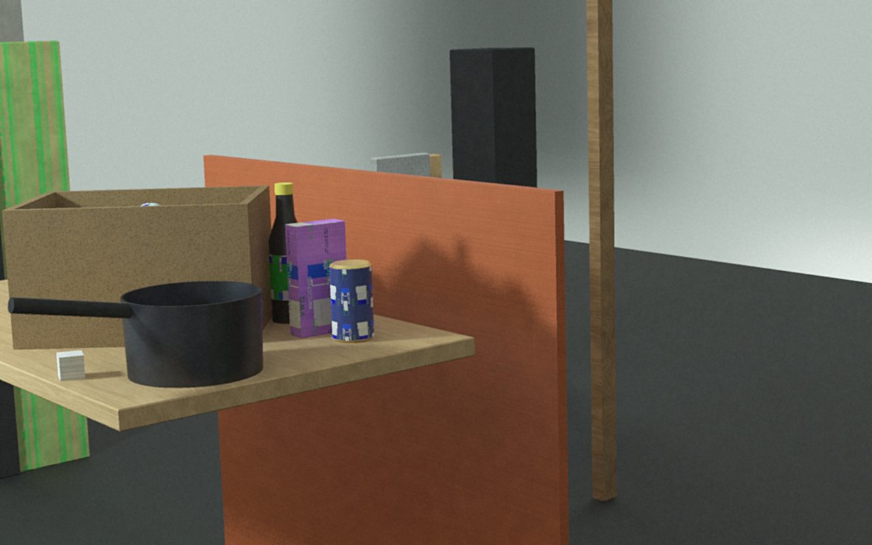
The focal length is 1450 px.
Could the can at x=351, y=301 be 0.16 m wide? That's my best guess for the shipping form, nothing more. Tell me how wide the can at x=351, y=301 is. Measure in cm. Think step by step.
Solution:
Depth ≈ 224.9 cm
Edges: (331, 302), (373, 300)
Apparent size = sqrt((373 - 331)^2 + (302 - 300)^2) = 42 px
Physical size = depth * apparent size / focal length = 224.9 * 42 / 1450 = 6.5 cm
